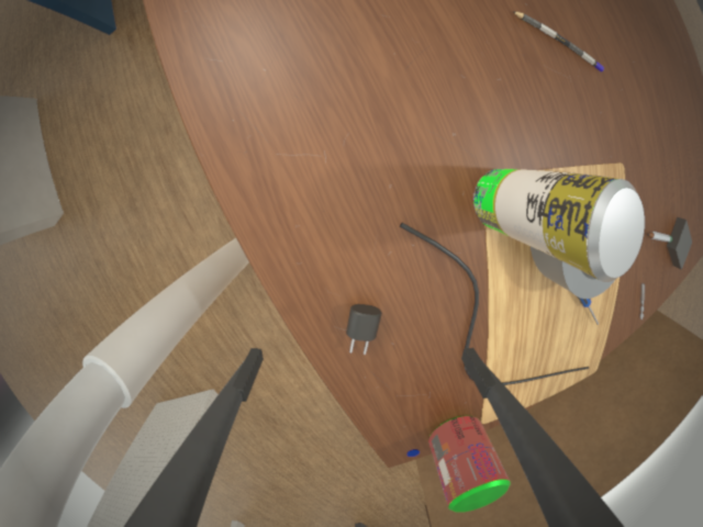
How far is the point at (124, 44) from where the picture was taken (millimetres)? 607
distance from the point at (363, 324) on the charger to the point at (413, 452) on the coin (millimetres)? 241
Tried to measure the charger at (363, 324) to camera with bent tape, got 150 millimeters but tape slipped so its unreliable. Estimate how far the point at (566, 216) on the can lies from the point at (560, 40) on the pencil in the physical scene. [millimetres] 234
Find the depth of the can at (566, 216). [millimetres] 109
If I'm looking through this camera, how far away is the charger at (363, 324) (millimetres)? 227
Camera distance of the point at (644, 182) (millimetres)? 215
